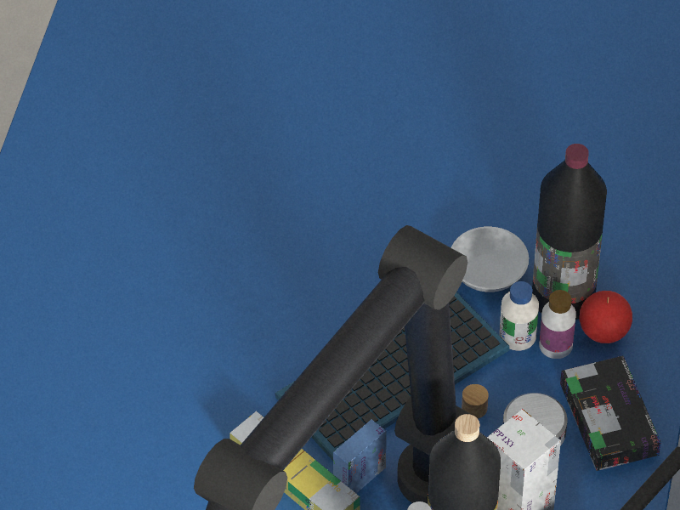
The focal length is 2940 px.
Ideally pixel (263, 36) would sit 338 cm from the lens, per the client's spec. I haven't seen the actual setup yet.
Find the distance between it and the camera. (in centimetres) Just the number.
438
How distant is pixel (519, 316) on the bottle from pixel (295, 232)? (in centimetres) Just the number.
37
